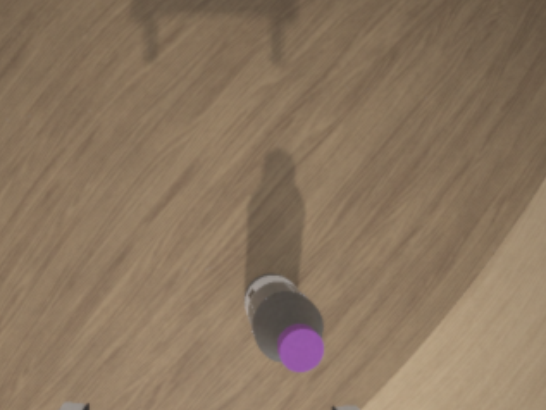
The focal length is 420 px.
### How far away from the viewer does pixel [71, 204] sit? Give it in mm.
394 millimeters

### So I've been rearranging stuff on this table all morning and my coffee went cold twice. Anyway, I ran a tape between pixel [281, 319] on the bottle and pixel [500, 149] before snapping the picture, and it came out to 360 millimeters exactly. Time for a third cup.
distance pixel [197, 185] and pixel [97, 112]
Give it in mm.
130 millimeters

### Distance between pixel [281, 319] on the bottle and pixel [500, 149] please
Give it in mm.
360 millimeters

